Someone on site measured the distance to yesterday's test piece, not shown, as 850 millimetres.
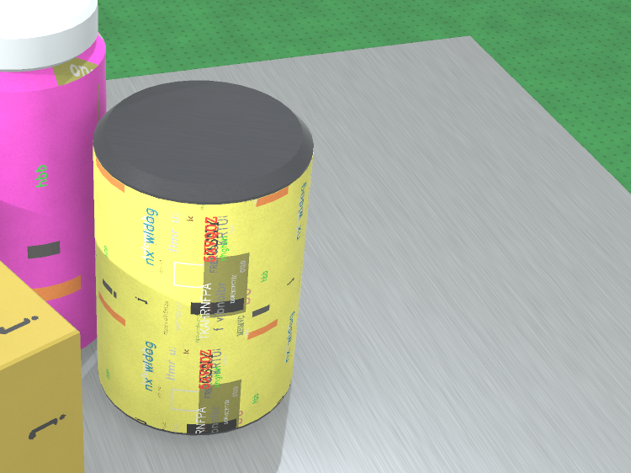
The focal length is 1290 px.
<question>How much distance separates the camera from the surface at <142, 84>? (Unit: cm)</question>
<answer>66.9 centimeters</answer>
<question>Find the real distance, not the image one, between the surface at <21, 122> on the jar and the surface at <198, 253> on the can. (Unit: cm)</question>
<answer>7.3 centimeters</answer>
